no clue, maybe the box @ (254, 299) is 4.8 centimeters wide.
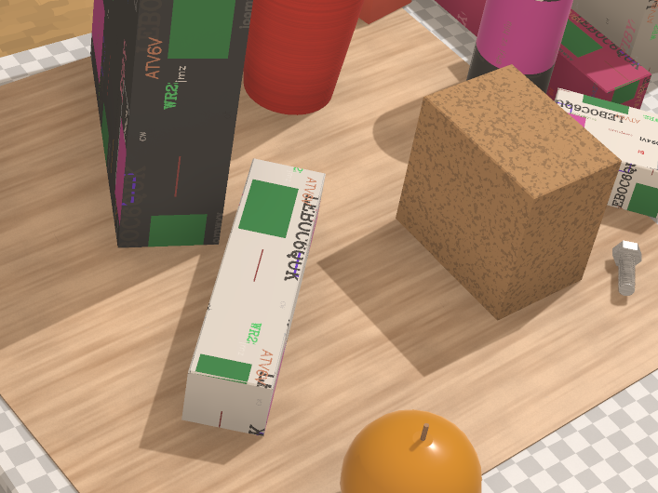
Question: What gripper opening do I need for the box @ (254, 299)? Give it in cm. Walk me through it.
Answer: Depth ~ 88.3 cm
Opposite edges: (214, 287), (294, 306)
Size in the image = sqrt((294 - 214)**2 + (306 - 287)**2) = 82 px
Focal length ~ 1690 px
Physical size = depth * size in the image / focal length = 88.3 * 82 / 1690 = 4.3 cm
